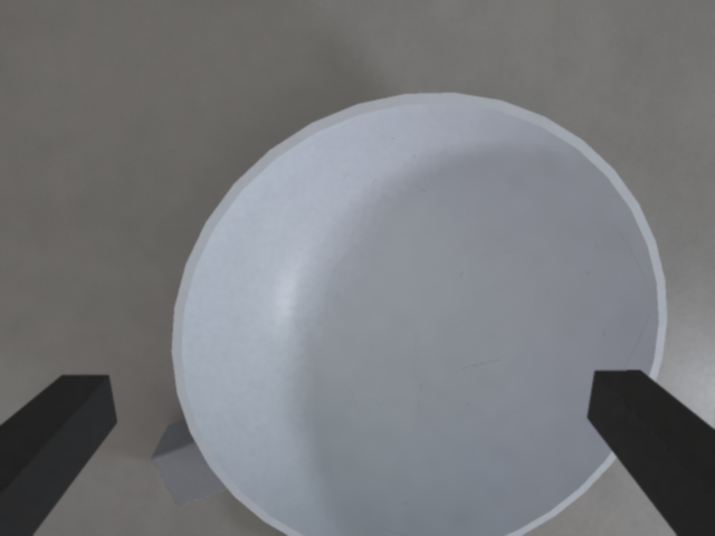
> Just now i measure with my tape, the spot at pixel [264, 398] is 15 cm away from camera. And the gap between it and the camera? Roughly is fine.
15 cm.
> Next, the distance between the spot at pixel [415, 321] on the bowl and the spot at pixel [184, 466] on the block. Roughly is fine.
~9 cm.
